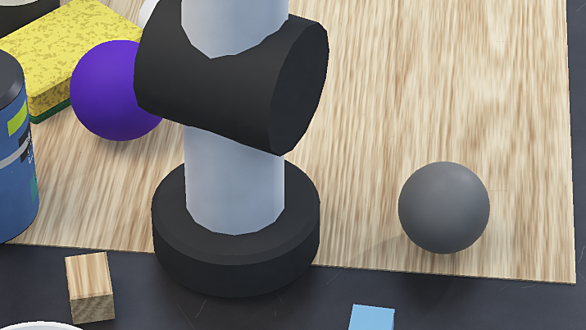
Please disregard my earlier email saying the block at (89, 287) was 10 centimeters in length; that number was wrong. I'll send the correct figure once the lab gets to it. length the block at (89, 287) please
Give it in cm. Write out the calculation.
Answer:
Depth ≈ 101.4 cm
Opposite edges: (85, 254), (94, 321)
Size in the image = √((94 − 85)² + (321 − 254)²) = 68 px
Focal length ≈ 1710 px
Physical size = depth × size in the image ÷ focal length = 101.4 × 68 ÷ 1710 = 4.0 cm
